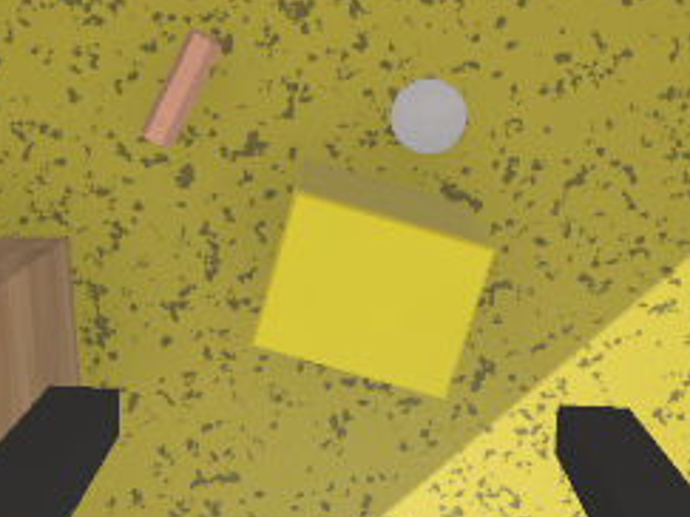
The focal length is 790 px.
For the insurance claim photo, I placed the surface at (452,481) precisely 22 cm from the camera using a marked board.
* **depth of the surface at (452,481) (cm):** 22
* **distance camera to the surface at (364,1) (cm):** 19
